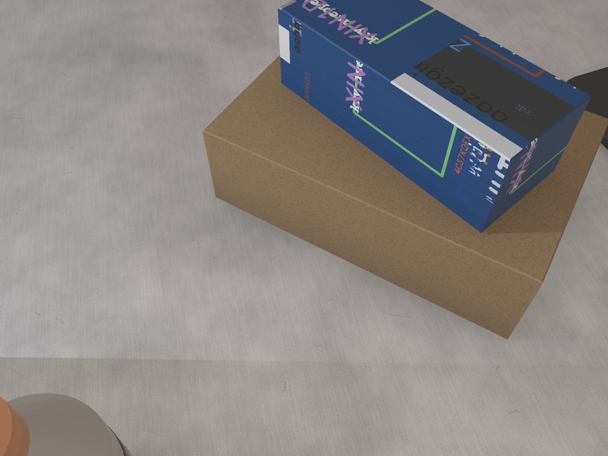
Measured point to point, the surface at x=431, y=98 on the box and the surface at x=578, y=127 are 12.7 cm apart.
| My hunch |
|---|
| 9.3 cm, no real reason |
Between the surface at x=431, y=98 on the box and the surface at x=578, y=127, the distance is 12.7 cm.
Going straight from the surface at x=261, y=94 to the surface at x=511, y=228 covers 17.9 cm.
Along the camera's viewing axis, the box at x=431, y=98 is 29 cm out.
